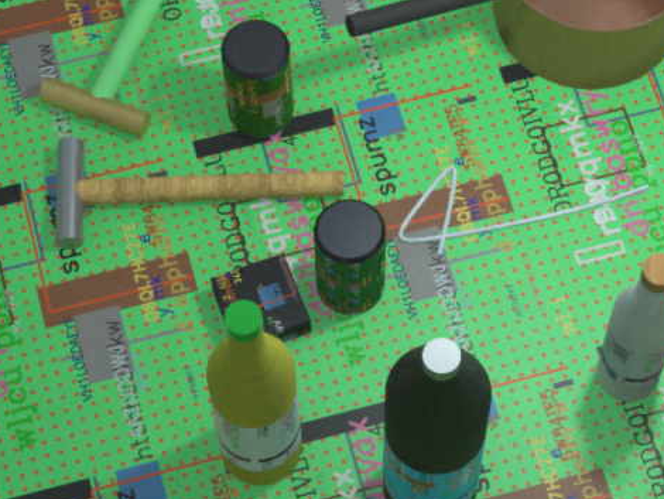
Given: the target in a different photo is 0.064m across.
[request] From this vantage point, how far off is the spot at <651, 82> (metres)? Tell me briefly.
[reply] The distance between the lens and the spot at <651, 82> is 2.04m.
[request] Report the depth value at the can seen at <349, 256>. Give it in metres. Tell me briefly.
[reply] The camera sees the can seen at <349, 256> at a depth of 1.83m.
